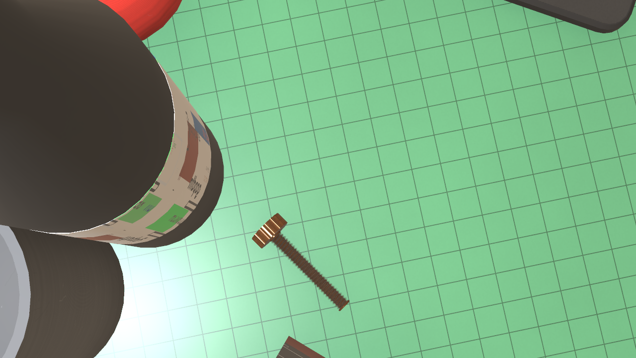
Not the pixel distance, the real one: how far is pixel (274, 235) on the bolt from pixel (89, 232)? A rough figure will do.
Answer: 0.11 metres
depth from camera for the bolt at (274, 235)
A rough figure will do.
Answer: 0.33 metres
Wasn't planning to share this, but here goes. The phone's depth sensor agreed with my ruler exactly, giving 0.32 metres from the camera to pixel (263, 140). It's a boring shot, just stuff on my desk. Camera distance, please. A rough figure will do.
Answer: 0.32 metres
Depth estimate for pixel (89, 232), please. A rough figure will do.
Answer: 0.22 metres
